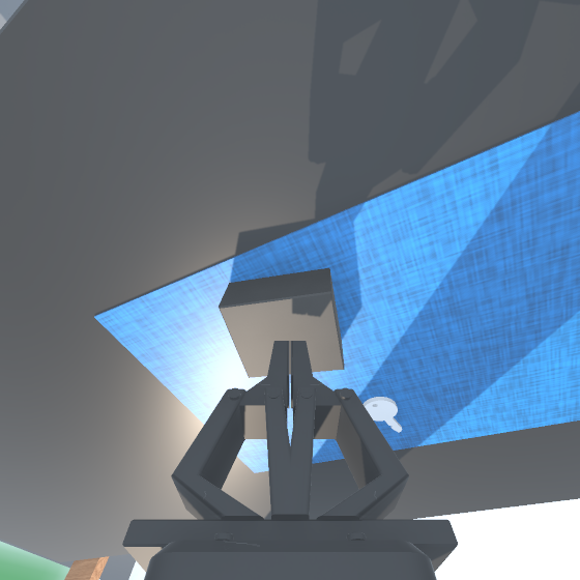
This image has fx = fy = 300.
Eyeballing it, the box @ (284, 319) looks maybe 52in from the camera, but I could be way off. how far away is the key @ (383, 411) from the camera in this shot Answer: ~9.2in
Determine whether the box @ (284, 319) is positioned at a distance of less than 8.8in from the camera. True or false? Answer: true
